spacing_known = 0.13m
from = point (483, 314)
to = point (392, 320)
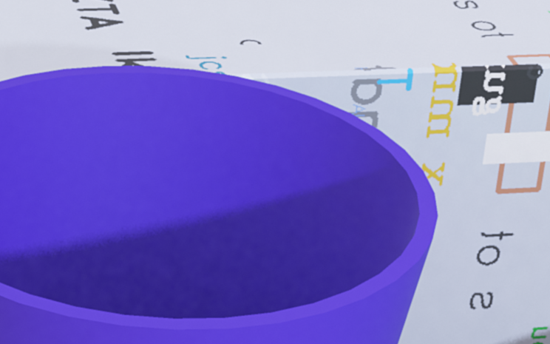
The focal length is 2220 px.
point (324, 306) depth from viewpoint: 0.322m
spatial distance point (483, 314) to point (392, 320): 0.13m
